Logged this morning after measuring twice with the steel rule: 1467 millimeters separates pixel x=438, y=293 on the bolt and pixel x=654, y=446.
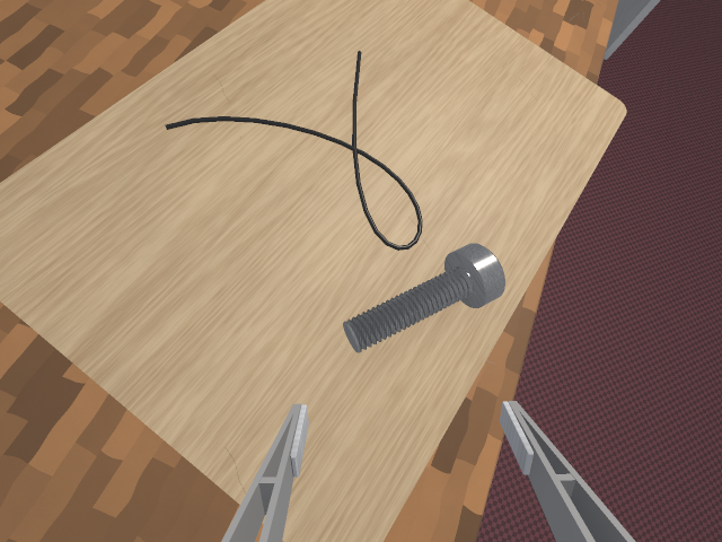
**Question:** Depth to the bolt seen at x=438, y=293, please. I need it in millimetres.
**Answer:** 209 millimeters

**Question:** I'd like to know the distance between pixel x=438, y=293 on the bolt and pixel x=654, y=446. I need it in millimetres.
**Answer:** 1467 millimeters

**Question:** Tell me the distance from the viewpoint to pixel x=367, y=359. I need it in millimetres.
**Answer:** 218 millimeters

